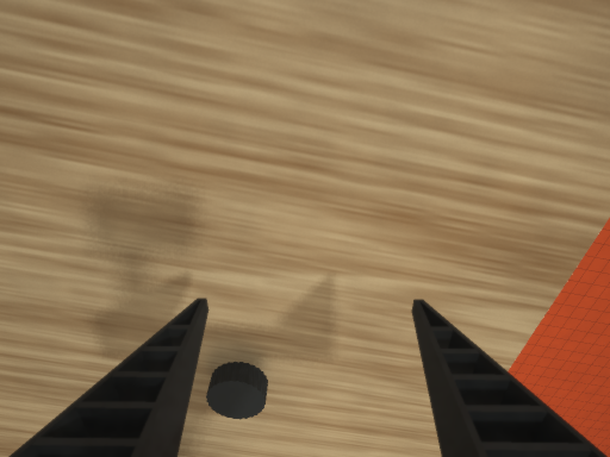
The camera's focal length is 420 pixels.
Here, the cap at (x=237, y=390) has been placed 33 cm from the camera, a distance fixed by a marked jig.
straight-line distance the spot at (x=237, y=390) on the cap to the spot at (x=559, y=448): 25.5 cm.
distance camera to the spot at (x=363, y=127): 23.8 cm.
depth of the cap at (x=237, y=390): 33 cm.
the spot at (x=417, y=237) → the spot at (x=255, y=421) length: 23.4 cm.
